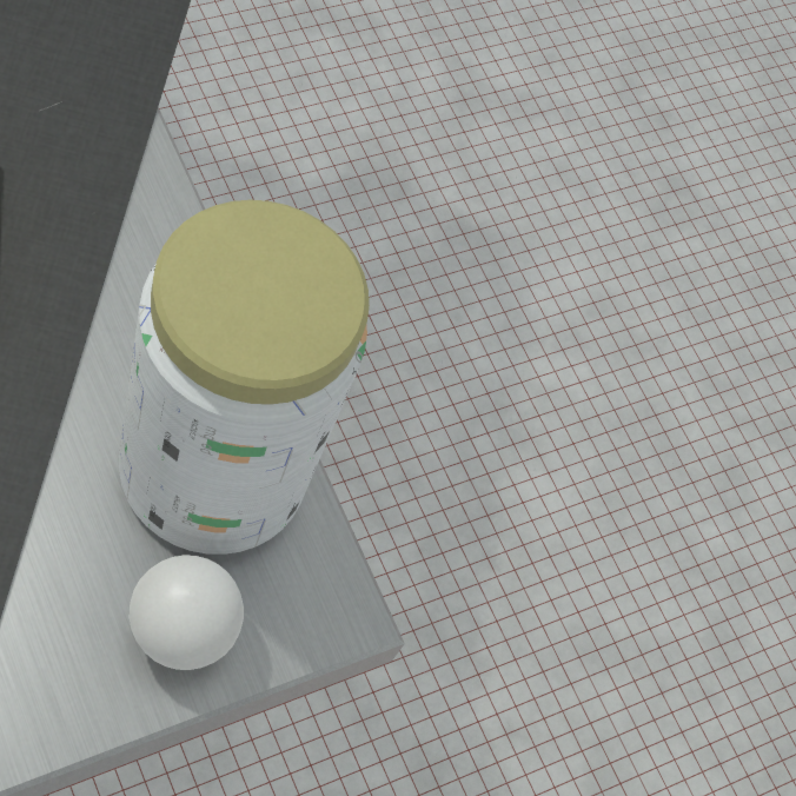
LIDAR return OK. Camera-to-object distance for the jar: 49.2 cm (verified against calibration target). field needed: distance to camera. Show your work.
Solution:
Depth = 49.2 cm (your figure)
Answer: 49.2 cm
